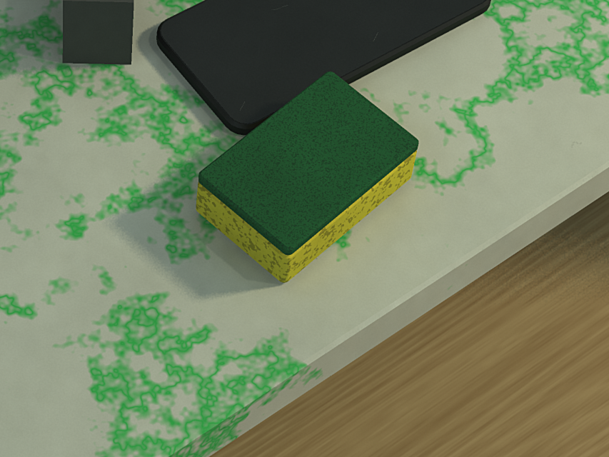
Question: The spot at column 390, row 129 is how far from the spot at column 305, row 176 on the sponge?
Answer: 1.9 in

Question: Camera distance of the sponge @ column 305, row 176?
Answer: 40 in

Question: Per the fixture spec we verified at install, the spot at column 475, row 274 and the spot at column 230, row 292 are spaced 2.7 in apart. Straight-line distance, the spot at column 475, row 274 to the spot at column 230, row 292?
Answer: 2.7 in

